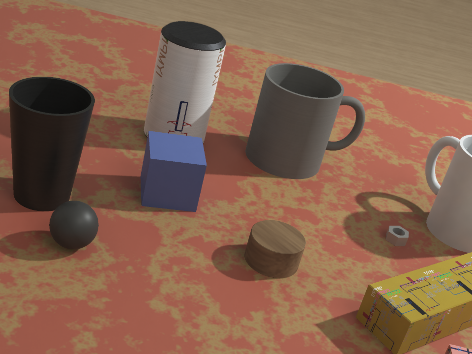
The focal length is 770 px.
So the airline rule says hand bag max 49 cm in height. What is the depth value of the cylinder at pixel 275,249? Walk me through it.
Actual size ≈ 4.6 cm
Opposite edges: (248, 240), (301, 257)
Size in pixels = sqrt((301 - 248)^2 + (257 - 240)^2) = 56 px
Depth = focal length * actual size / size in pixels = 770 * 4.6 / 56 = 63.2 cm
